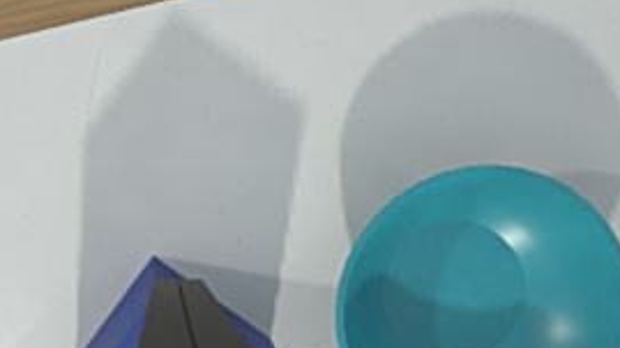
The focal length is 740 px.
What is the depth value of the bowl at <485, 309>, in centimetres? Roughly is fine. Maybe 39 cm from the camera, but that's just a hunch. 33
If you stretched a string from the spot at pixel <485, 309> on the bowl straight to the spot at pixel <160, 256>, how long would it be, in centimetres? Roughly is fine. 13
